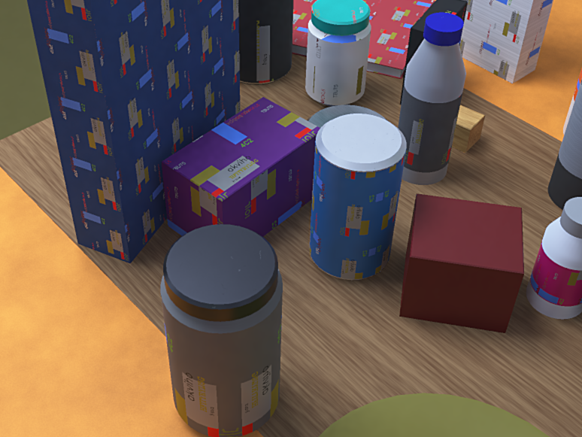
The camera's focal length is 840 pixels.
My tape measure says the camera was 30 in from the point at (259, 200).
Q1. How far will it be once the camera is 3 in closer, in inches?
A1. 27

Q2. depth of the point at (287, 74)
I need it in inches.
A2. 39.3

